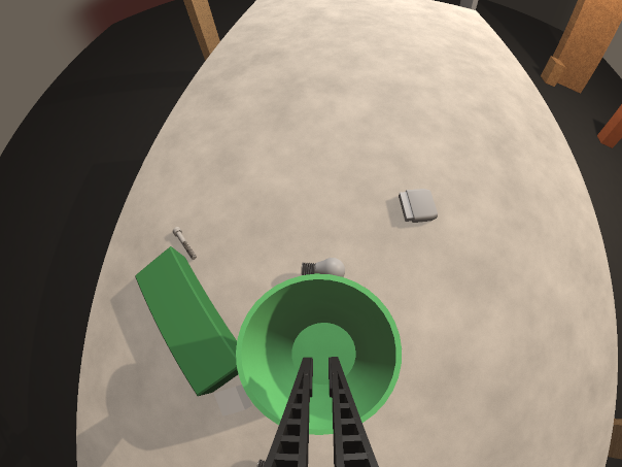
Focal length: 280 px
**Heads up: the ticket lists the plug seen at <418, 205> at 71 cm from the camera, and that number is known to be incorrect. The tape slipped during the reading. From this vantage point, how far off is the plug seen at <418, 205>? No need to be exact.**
about 26 cm

